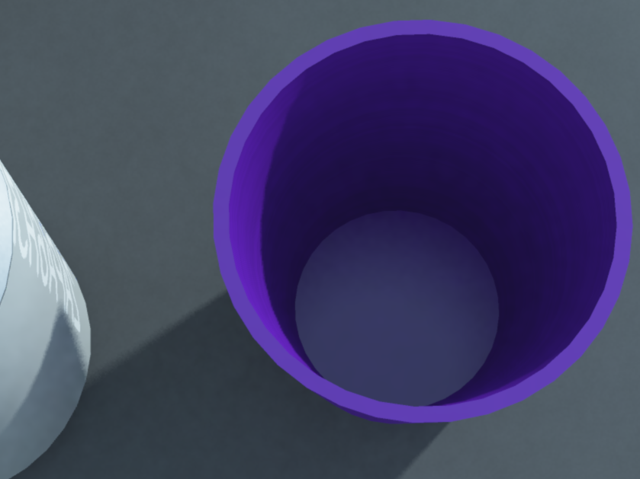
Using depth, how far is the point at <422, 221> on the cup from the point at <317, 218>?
Approx. 1.2 inches
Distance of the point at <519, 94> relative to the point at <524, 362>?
Approx. 2.2 inches
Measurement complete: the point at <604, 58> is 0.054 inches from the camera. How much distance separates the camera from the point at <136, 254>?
Approx. 15 inches
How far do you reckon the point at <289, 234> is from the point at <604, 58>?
Approx. 4 inches
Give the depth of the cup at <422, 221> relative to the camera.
Approx. 15 inches
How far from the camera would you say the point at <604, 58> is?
0.054 inches can't be right. It looks like about 15.6 inches.
